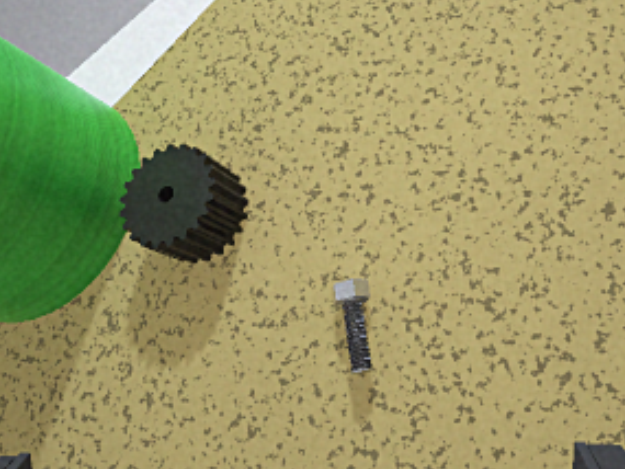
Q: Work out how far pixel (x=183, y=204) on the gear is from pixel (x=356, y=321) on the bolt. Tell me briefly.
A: Close to 6.1 centimetres.
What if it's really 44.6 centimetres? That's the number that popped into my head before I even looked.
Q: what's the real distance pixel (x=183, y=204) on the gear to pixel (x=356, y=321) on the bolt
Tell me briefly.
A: It comes to 6.1 centimetres.
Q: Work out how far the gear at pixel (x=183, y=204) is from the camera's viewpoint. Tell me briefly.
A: Its depth is about 18.2 centimetres.
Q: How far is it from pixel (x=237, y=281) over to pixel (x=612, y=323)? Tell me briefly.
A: About 10.7 centimetres.
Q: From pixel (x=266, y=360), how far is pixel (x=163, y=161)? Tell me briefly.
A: It's about 6.7 centimetres.
